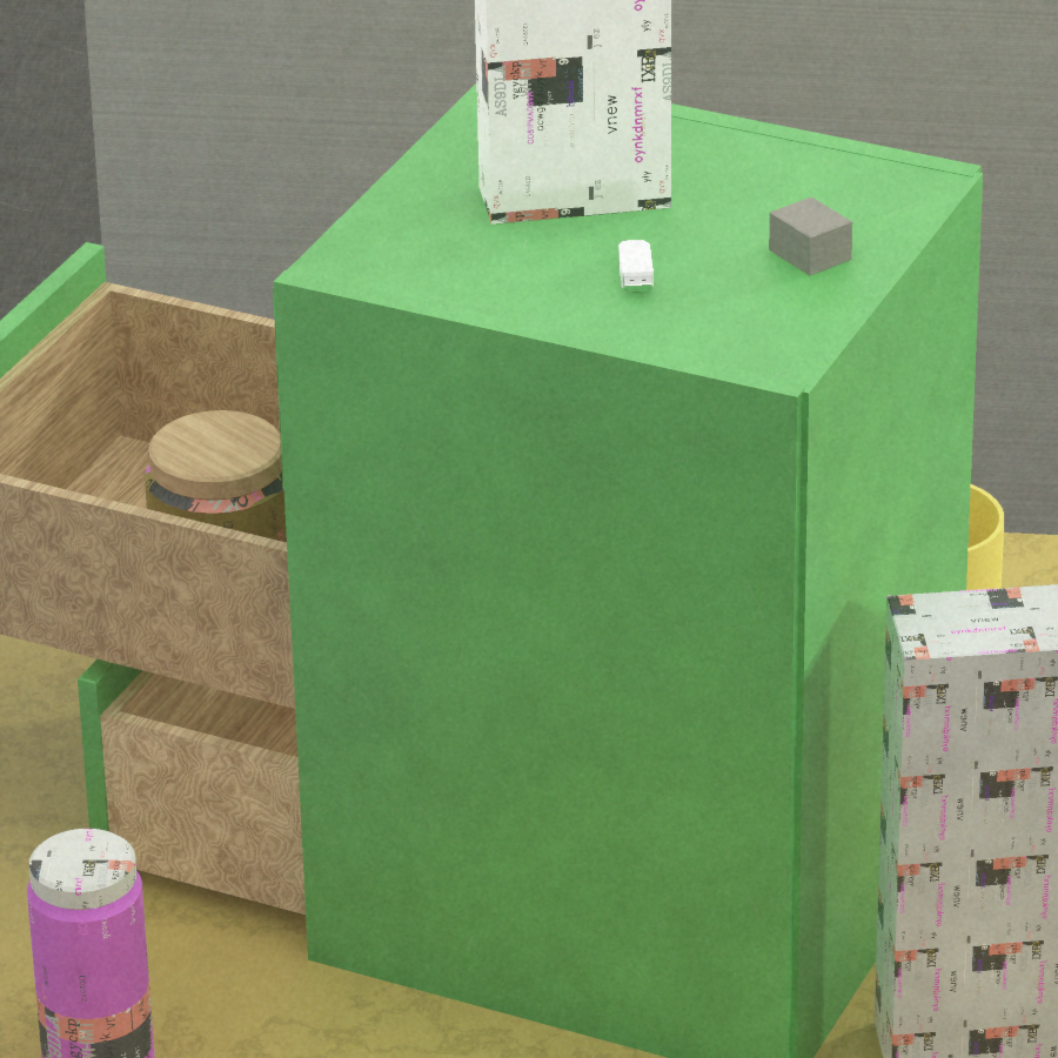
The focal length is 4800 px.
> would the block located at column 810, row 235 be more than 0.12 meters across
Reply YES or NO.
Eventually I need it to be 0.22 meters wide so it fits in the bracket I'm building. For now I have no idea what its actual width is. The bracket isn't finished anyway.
NO
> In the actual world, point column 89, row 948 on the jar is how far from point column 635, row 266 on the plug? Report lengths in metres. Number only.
0.47
